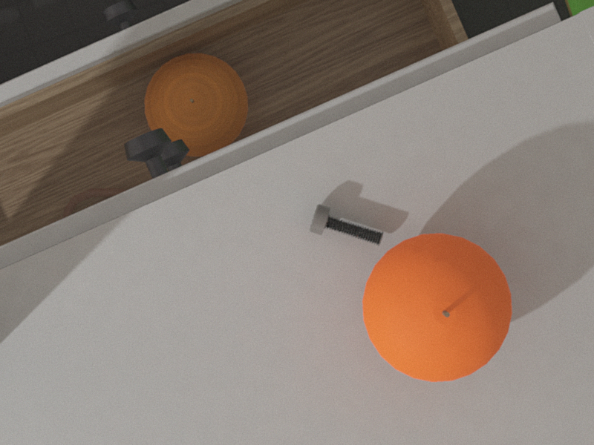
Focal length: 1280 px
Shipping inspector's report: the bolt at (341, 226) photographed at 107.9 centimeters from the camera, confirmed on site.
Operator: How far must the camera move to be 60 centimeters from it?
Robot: 47.9 centimeters
